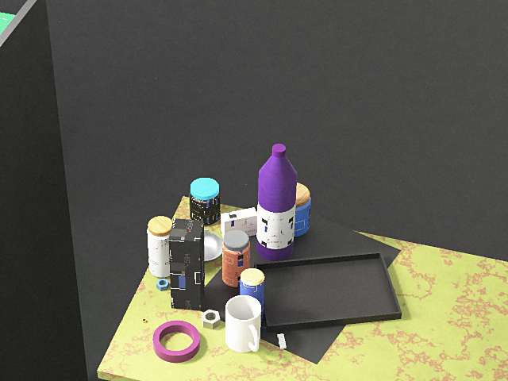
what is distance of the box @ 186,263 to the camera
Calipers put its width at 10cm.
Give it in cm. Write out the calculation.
Real size = 10.0 cm (given)
Endpoints: (170, 264), (204, 264)
Apparent size = 204 - 170 = 34 px
Focal length ≈ 1200 px
Depth = focal length · real size / apparent size = 1200 · 10.0 / 34 = 352.9 cm
